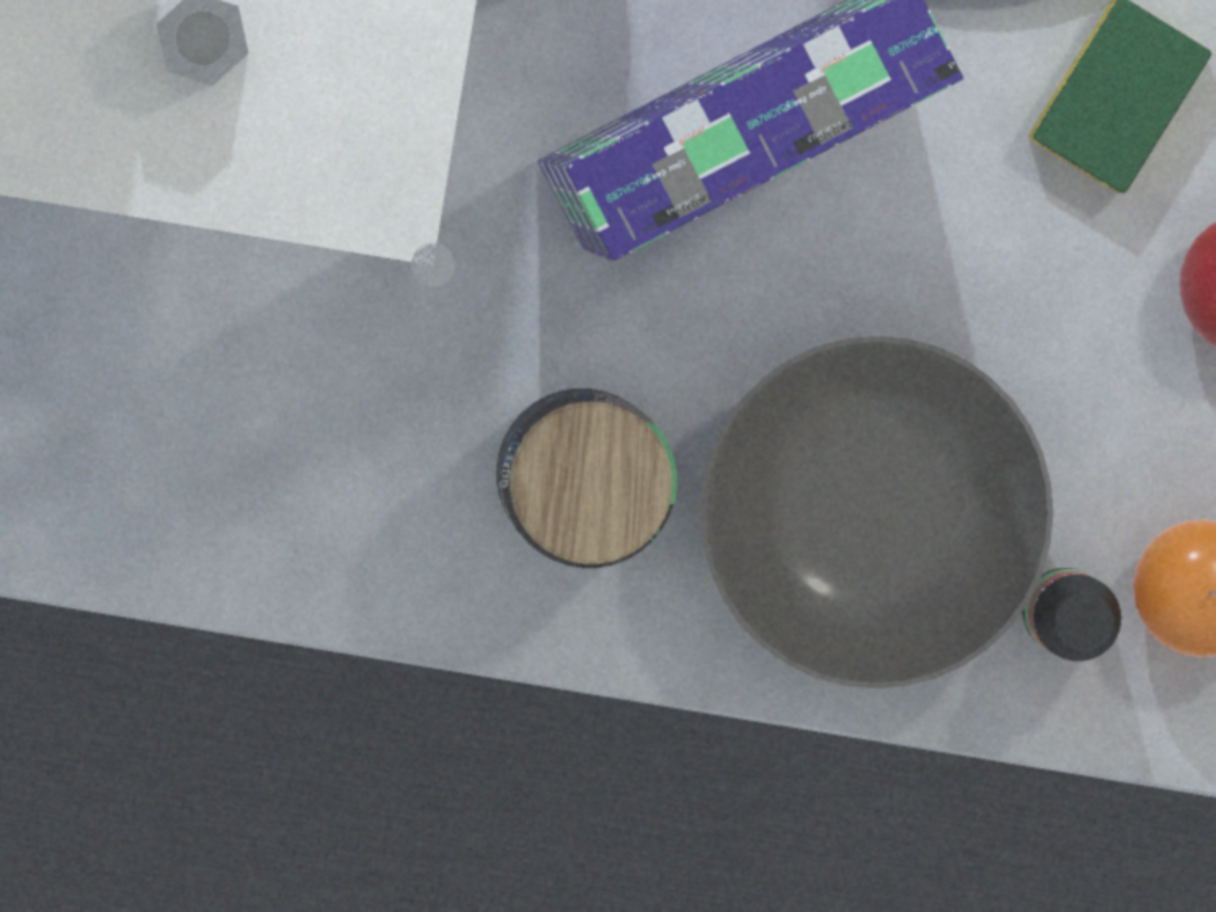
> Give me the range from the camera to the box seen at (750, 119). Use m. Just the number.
3.74
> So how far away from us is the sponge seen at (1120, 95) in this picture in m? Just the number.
3.99
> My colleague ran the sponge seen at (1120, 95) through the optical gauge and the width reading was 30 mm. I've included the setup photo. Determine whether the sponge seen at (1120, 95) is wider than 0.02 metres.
Yep.
